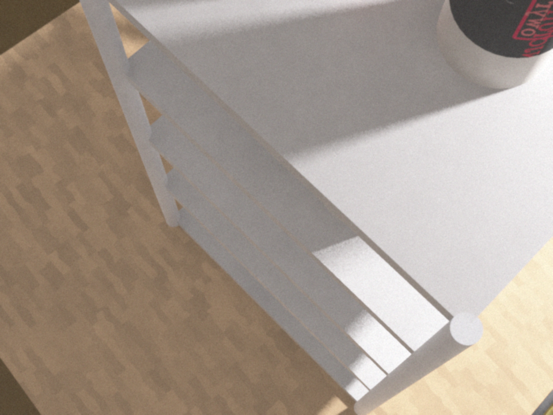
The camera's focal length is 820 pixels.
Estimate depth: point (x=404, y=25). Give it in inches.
21.1 in from the camera.

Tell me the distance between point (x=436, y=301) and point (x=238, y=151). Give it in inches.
9.2 in or so.

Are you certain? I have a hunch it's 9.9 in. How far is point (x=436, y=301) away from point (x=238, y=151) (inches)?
It's about 9.2 in.

